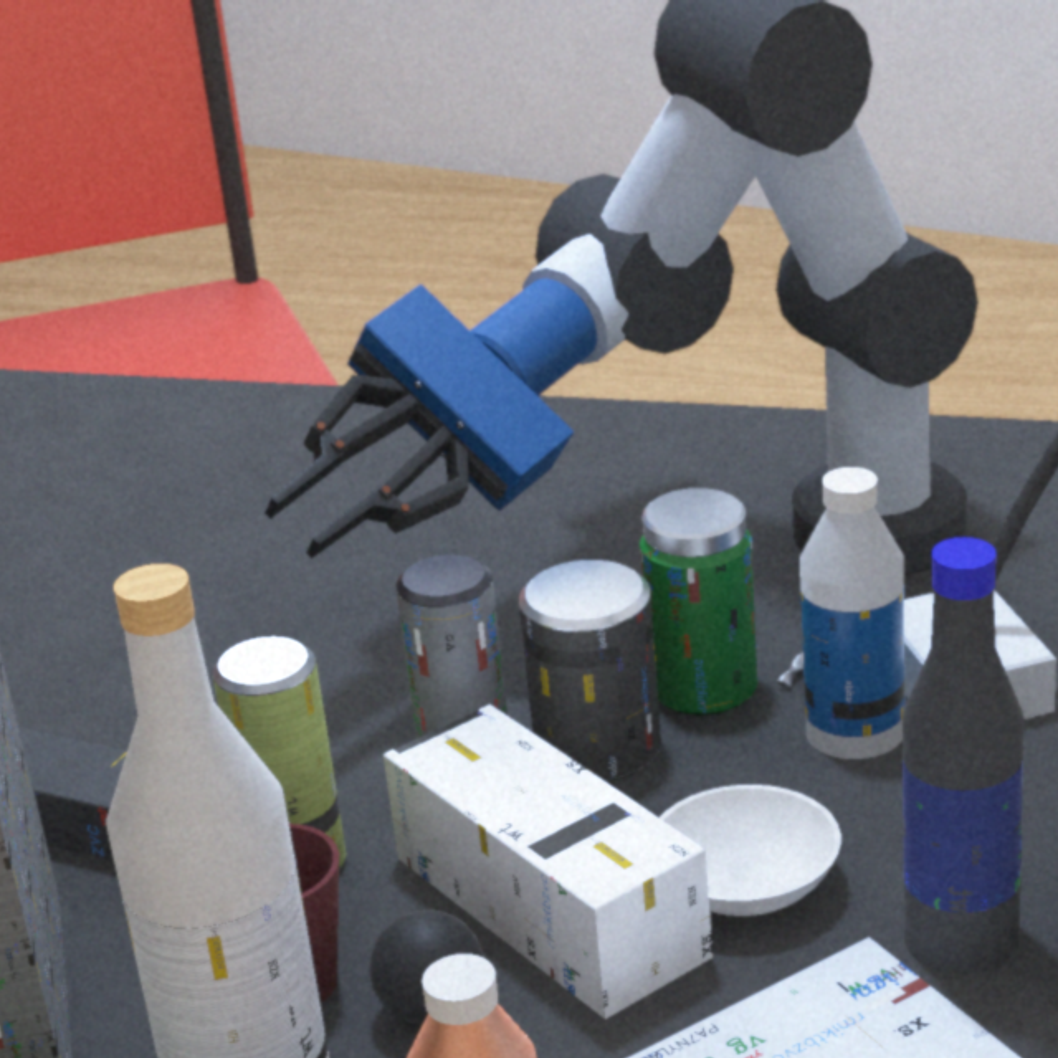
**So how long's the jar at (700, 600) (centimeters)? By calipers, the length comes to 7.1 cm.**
The overall length of the jar at (700, 600) works out to 7.1 cm.

